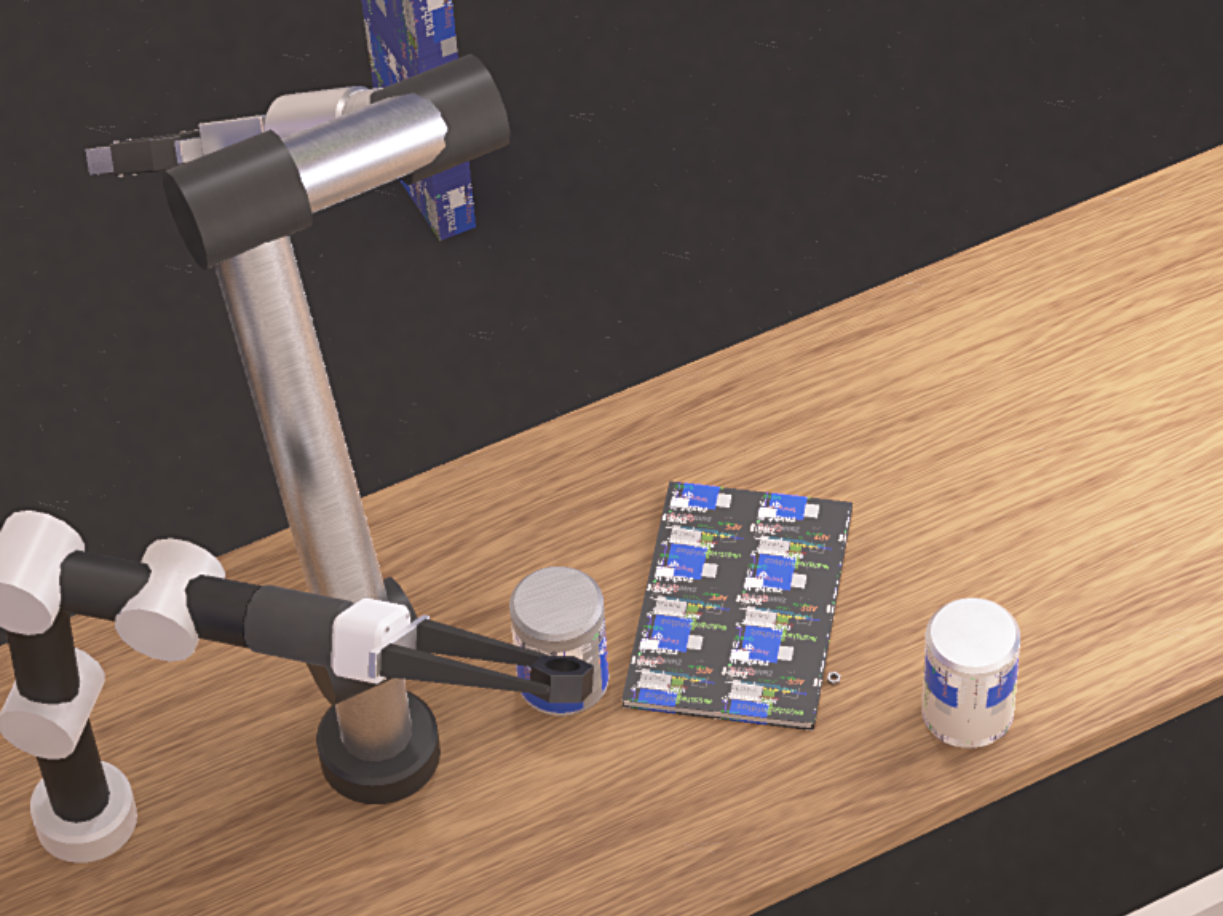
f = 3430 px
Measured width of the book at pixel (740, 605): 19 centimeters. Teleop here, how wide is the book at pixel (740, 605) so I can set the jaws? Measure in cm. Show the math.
Real span ≈ 19.0 cm (given)
No estimate is needed, so the answer is 19.0 cm.
